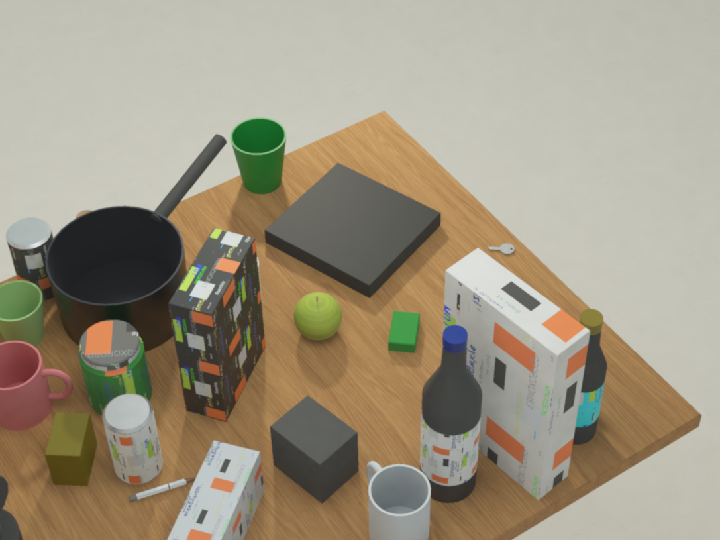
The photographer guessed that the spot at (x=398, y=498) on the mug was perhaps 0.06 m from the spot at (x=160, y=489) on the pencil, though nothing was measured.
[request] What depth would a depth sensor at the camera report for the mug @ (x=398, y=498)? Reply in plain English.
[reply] The depth of the mug @ (x=398, y=498) is 1.9 m.
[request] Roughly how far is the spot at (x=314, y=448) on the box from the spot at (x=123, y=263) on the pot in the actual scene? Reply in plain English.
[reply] Going straight from the spot at (x=314, y=448) on the box to the spot at (x=123, y=263) on the pot covers 0.53 m.
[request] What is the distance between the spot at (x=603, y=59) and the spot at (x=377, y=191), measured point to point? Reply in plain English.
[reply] A string stretched from the spot at (x=603, y=59) to the spot at (x=377, y=191) would measure 1.86 m.
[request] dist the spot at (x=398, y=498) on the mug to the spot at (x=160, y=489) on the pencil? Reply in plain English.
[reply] Between the spot at (x=398, y=498) on the mug and the spot at (x=160, y=489) on the pencil, the distance is 0.32 m.
